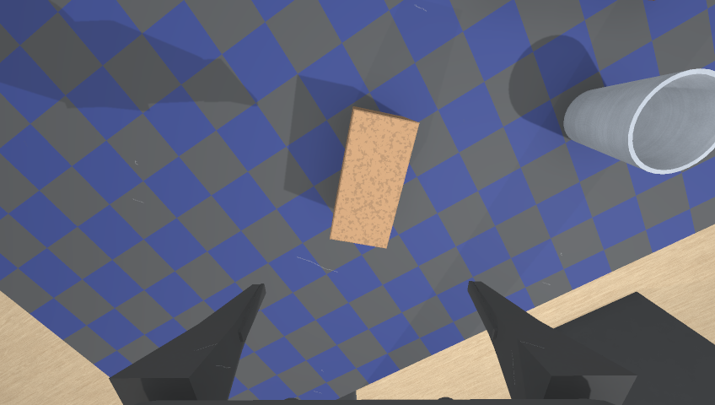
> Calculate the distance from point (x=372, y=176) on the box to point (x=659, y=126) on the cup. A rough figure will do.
~9 in.
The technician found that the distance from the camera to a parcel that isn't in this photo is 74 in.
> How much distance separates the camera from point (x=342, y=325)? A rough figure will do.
~14 in.
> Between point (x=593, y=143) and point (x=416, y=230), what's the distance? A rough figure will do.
~7 in.
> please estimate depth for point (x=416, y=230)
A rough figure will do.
~12 in.
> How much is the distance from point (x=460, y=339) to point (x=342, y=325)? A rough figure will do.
~6 in.
